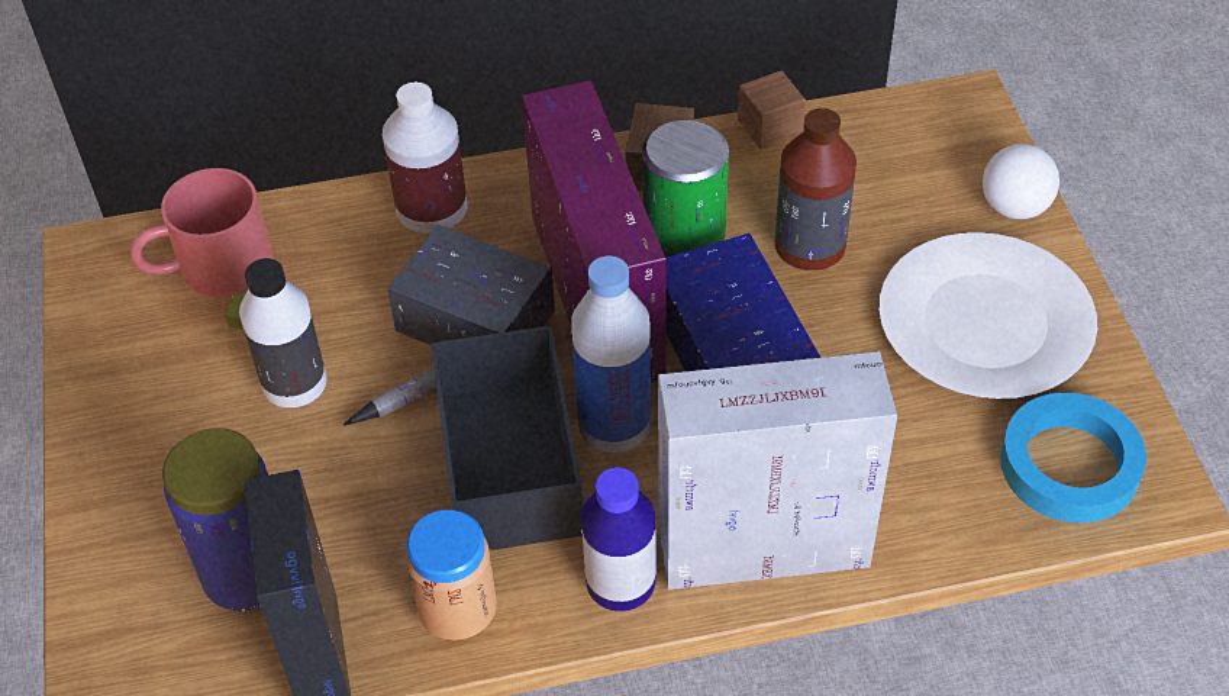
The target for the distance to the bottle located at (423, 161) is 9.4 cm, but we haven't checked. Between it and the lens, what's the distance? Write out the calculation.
Actual size ≈ 6.3 cm
Endpoints: (388, 162), (459, 152)
Size in the image = √((459 - 388)² + (162 - 152)²) = 72 px
Focal length ≈ 1700 px
Distance from the camera = focal length × actual size / size in the image = 1700 × 6.3 / 72 = 148.8 cm
